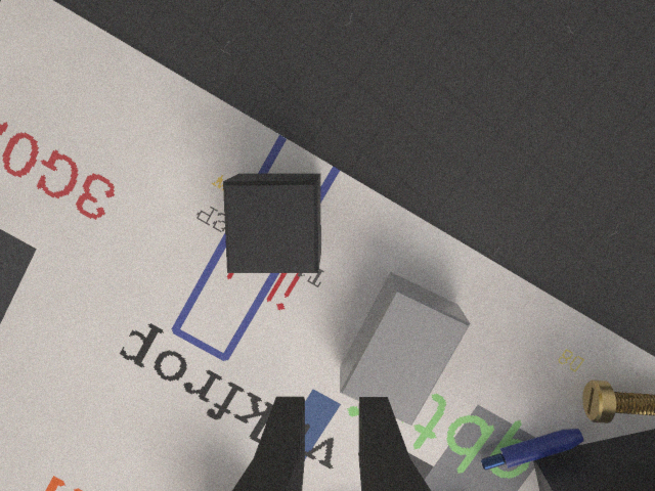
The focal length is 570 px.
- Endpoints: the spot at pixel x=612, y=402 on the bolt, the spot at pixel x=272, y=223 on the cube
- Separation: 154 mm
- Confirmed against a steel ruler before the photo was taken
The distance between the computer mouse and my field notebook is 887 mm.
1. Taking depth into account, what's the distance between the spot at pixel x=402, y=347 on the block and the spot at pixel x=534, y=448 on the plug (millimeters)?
82
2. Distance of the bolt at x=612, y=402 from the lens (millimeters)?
228
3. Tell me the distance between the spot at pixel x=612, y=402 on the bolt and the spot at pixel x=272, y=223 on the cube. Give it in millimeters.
154
